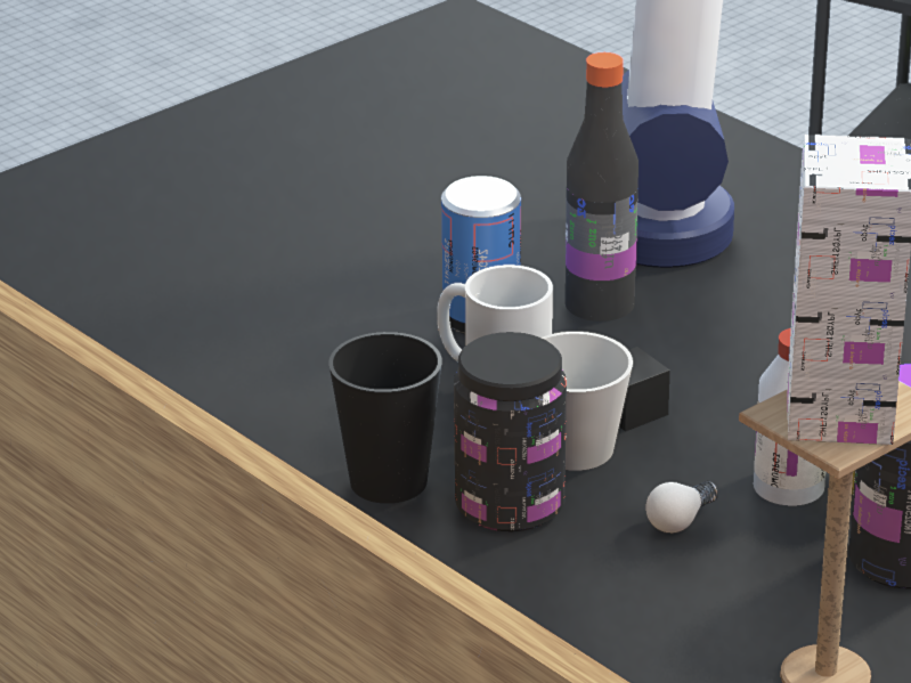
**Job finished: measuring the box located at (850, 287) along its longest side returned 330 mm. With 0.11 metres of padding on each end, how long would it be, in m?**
0.55 metres

